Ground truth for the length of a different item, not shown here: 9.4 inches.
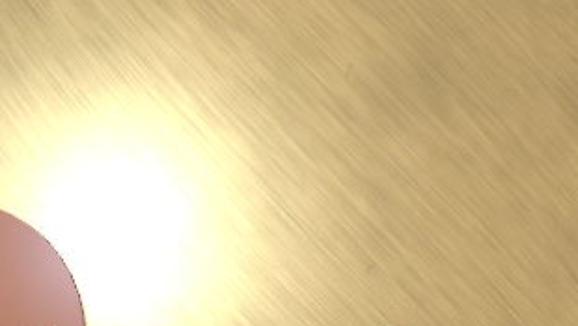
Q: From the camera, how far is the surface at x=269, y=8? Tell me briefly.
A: The distance between the lens and the surface at x=269, y=8 is 9.2 inches.
